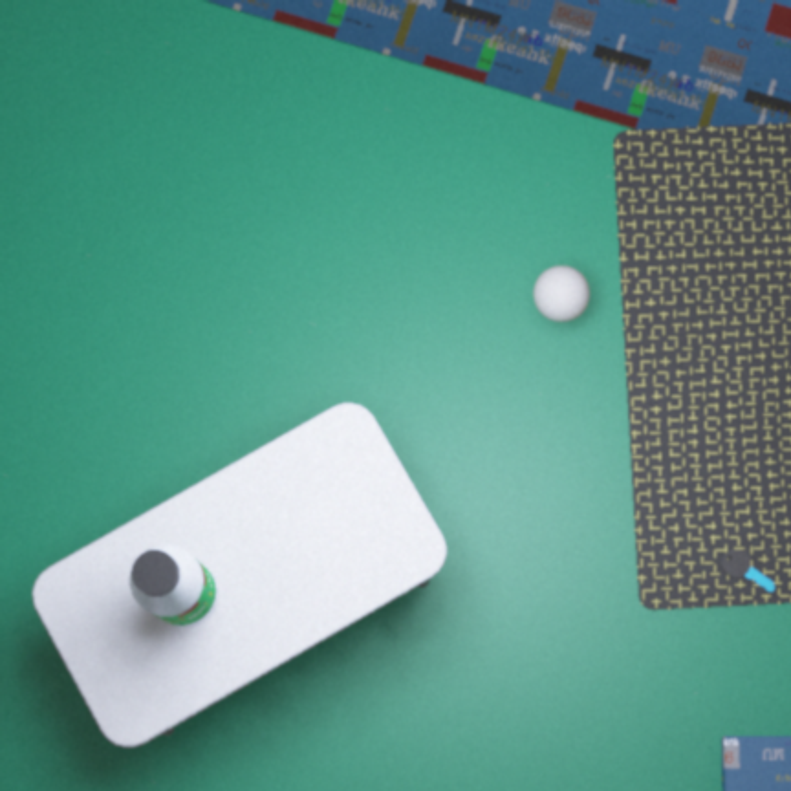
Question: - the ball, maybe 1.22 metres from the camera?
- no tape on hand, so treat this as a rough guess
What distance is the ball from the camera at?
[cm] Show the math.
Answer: Actual size ≈ 4.0 cm
Edge pixels: (535, 293), (588, 293)
Size in pixels = 588 - 535 = 53 px
Focal length ≈ 2080 px
Depth = focal length × actual size / size in pixels = 2080 × 4.0 / 53 = 157.0 cm
